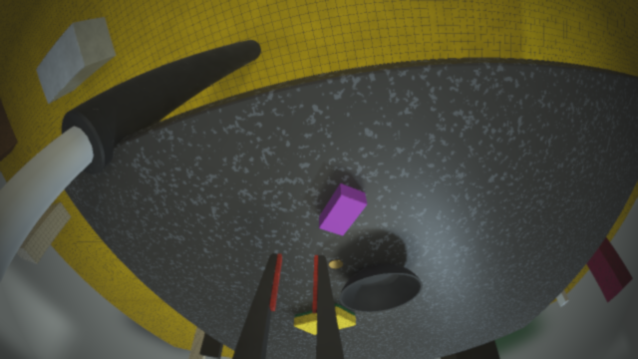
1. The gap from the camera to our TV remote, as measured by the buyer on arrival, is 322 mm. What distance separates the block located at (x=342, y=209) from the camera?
237 mm
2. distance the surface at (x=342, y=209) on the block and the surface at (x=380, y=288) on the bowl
199 mm
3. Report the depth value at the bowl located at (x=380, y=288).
353 mm
